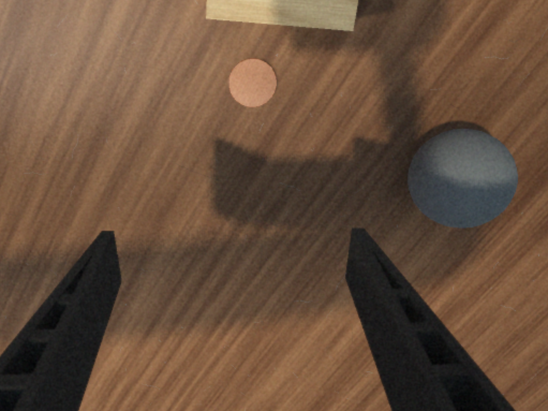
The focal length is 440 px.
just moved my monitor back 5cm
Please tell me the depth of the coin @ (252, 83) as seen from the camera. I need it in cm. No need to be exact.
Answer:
19
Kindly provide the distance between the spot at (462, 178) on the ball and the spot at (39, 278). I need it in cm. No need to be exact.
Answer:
21
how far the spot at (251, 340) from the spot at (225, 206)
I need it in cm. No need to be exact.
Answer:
9
